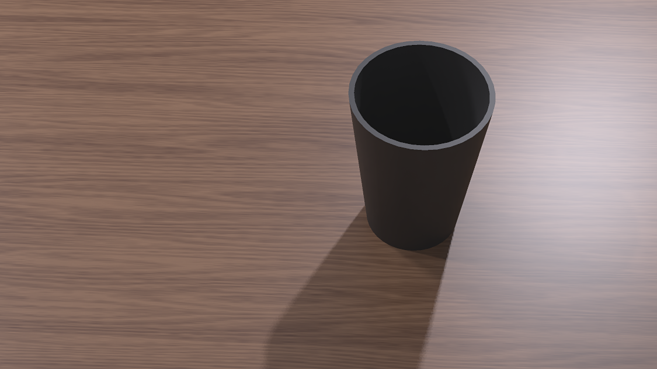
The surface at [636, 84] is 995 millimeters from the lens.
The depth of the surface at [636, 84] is 995 millimeters.
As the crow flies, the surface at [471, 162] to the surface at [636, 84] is 249 millimeters.
